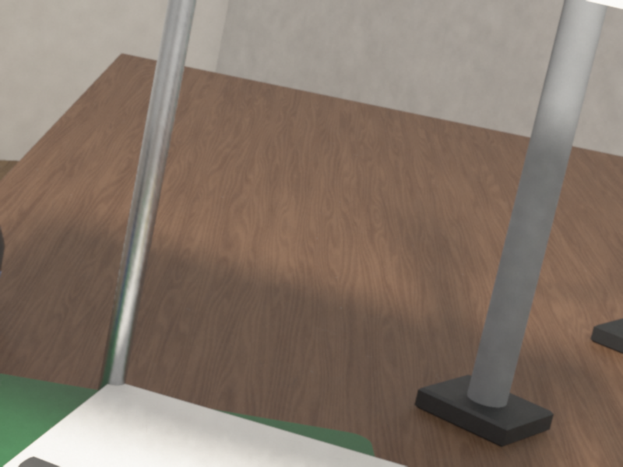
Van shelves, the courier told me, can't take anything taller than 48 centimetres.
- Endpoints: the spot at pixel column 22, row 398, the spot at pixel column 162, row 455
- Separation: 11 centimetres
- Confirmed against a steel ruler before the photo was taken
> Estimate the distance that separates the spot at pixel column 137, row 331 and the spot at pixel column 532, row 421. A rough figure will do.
About 28 centimetres
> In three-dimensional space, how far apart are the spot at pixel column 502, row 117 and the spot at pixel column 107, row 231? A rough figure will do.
About 269 centimetres
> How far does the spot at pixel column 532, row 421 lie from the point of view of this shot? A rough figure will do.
About 105 centimetres
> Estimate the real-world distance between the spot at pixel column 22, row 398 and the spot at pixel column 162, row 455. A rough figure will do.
11 centimetres
